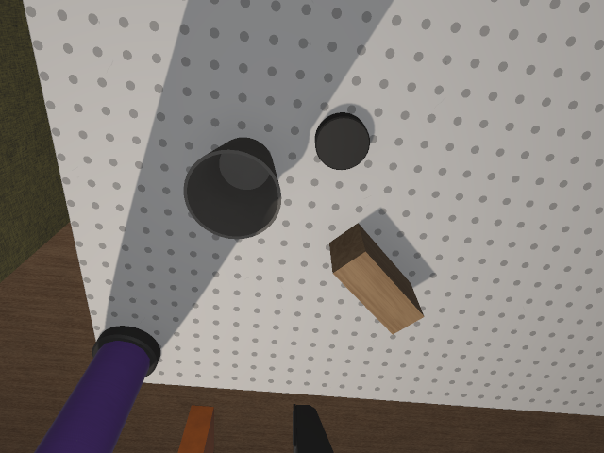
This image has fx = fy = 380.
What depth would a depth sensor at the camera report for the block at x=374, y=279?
I'd say 41.5cm.
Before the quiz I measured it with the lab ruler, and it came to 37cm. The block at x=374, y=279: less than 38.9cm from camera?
Yes
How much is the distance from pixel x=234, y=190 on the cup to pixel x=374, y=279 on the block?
16.3cm
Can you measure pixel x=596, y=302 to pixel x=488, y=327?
12.7cm
